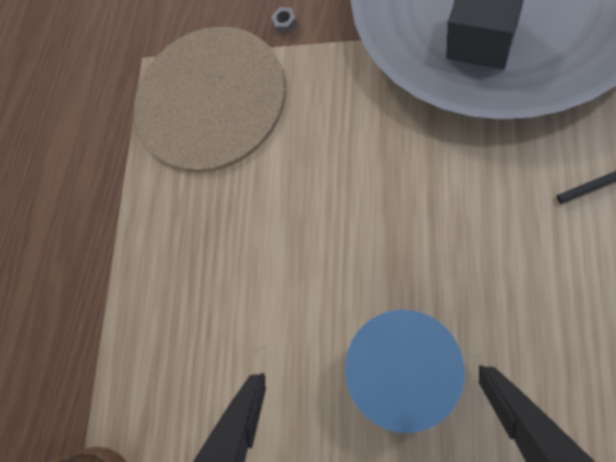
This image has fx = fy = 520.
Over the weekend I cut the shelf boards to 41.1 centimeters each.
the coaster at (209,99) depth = 30.5 centimeters.
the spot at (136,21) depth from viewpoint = 33.9 centimeters.
